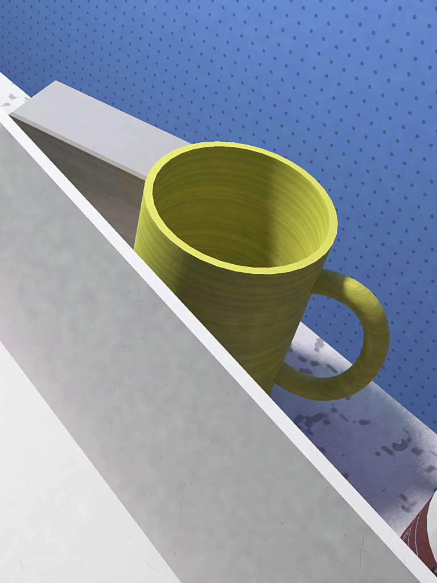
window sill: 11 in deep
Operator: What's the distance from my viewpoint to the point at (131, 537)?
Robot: Approx. 11.9 in
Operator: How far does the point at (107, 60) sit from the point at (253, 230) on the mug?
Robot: Approx. 13.1 in
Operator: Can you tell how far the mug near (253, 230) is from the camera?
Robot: Approx. 13.6 in
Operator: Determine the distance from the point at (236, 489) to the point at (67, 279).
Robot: Approx. 3.7 in
